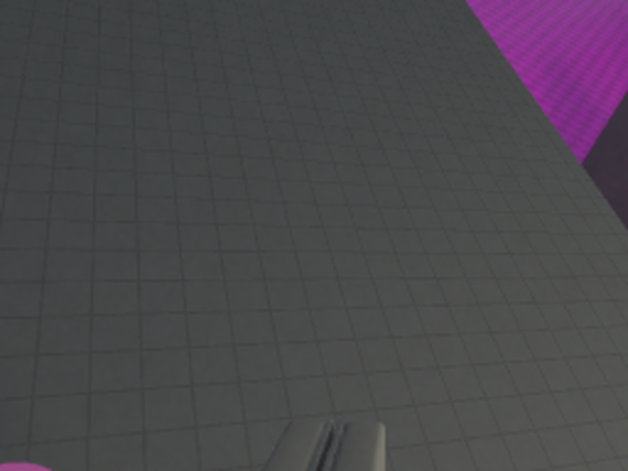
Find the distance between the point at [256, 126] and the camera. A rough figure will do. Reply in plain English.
It's 34 centimetres away.
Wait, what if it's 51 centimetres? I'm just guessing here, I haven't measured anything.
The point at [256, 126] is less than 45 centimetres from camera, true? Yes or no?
Yes.
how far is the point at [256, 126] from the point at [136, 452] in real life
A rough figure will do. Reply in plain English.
About 18 centimetres apart.
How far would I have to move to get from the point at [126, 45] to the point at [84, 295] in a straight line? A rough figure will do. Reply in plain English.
They're about 17 centimetres apart.
